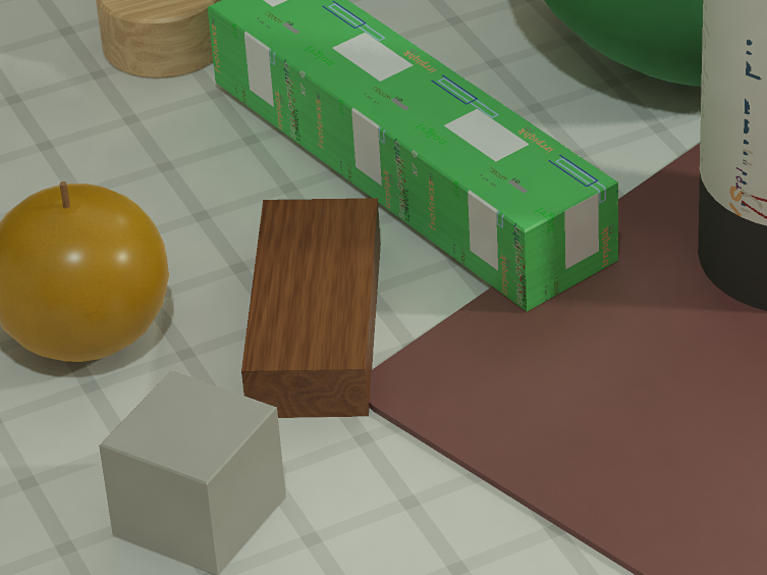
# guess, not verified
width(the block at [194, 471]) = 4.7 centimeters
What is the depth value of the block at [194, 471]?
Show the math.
Actual size ≈ 6.6 cm
Opposite edges: (106, 437), (279, 503)
Size in the image = √((279 − 106)² + (503 − 437)²) = 185 px
Focal length ≈ 2780 px
Distance from the camera = focal length × actual size / size in the image = 2780 × 6.6 / 185 = 99.2 cm
